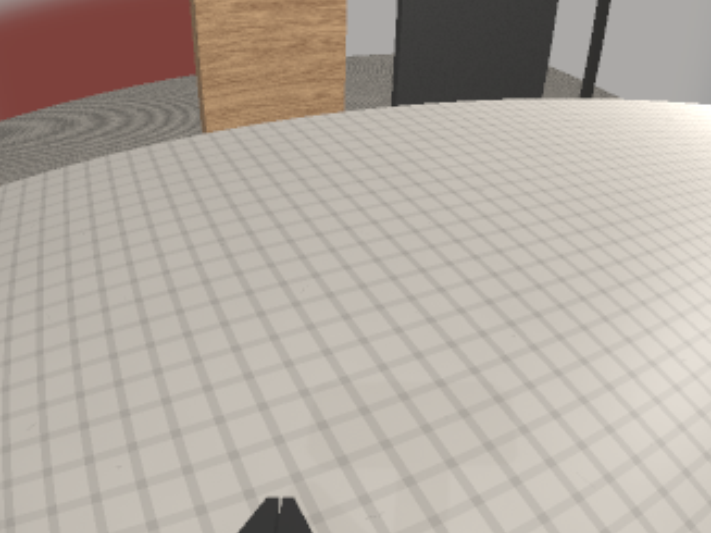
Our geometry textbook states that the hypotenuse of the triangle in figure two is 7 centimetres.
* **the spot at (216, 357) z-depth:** 21 centimetres
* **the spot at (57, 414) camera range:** 18 centimetres
